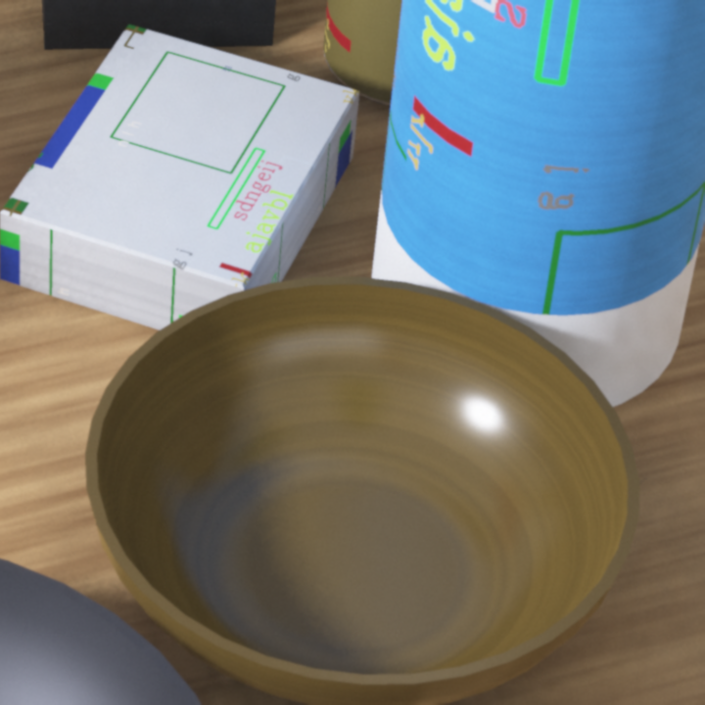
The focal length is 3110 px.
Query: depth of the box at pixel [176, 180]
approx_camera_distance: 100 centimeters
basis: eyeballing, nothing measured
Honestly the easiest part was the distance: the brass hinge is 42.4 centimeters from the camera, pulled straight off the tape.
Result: 87.9 centimeters
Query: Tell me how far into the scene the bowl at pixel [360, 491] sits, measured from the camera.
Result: 82.8 centimeters
